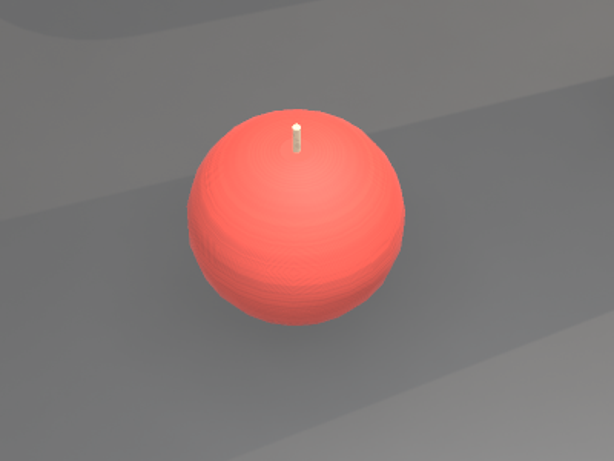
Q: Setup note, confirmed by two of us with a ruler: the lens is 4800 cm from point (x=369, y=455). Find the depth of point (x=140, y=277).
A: Roughly 58.6 cm
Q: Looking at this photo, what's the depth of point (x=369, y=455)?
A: About 54.4 cm, going by the photo. Is 4800 cm a typo?
